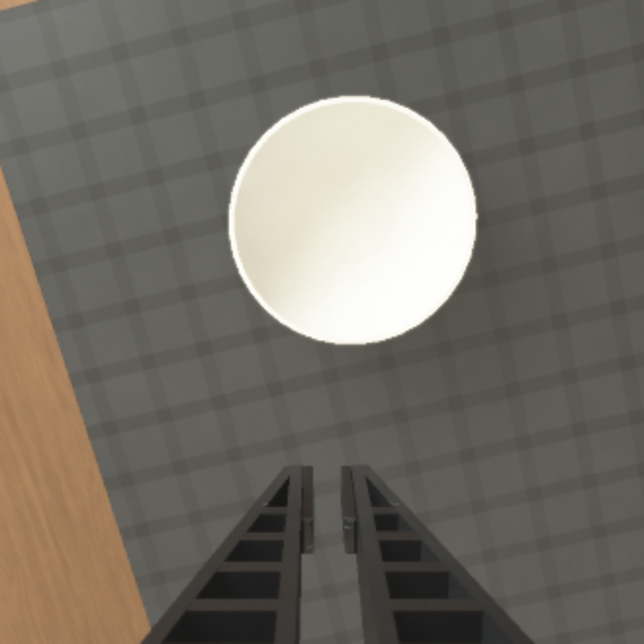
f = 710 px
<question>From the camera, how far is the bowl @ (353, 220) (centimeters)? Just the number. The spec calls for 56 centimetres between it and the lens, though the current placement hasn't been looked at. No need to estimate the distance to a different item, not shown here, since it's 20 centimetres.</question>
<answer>47.1</answer>
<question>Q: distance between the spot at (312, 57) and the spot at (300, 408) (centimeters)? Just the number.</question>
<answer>23.5</answer>
